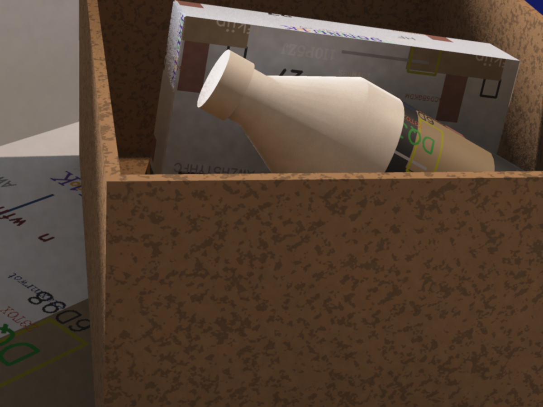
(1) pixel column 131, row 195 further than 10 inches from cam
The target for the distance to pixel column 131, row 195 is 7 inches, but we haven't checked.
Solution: yes
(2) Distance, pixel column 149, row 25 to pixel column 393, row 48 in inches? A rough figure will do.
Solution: They're about 10 inches apart.
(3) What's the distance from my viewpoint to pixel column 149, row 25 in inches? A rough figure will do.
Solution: It's 31 inches away.
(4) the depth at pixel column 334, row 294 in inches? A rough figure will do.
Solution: It's 18 inches away.
